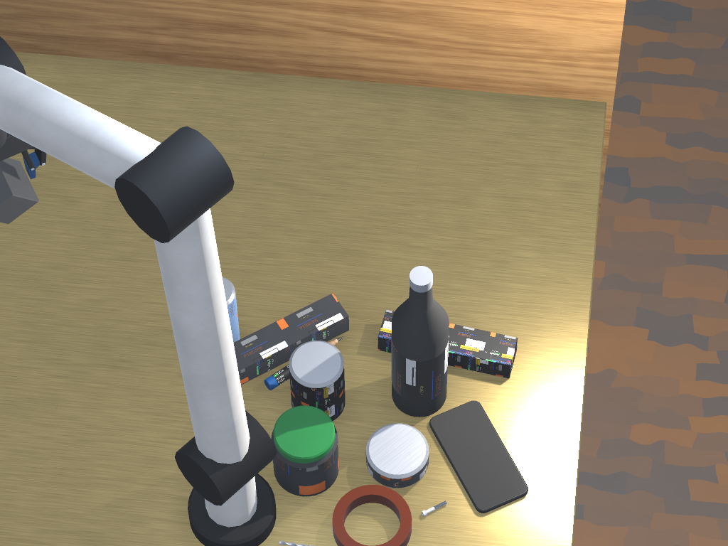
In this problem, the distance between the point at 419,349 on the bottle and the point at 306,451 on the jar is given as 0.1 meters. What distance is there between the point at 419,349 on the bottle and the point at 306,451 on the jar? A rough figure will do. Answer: 0.1 meters
